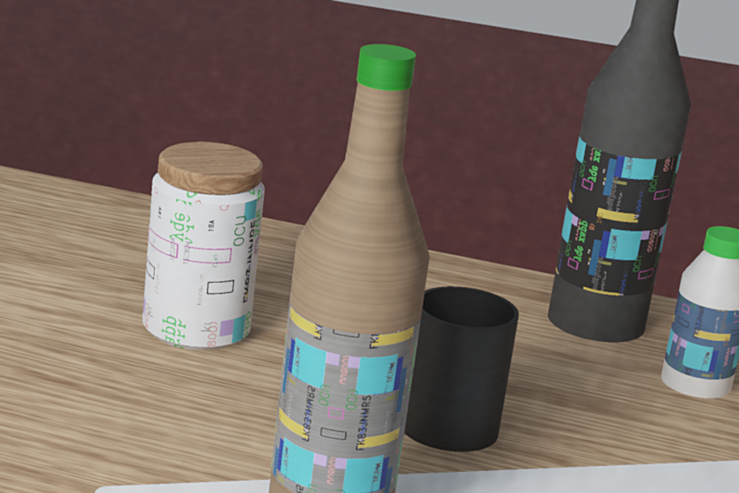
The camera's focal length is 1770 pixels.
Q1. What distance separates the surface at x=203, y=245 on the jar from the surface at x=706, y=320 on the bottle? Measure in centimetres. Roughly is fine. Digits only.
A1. 37

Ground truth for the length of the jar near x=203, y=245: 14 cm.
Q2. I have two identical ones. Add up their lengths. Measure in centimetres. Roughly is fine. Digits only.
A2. 28

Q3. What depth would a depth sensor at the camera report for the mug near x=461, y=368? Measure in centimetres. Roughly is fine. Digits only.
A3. 107

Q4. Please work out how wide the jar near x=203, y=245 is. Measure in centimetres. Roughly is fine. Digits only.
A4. 7

